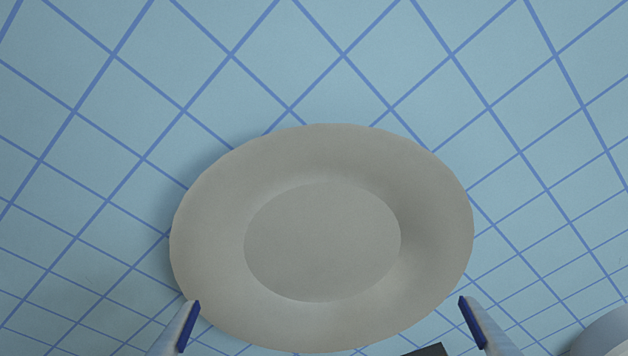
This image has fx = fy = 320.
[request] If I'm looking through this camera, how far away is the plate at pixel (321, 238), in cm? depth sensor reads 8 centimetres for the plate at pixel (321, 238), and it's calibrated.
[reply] 8
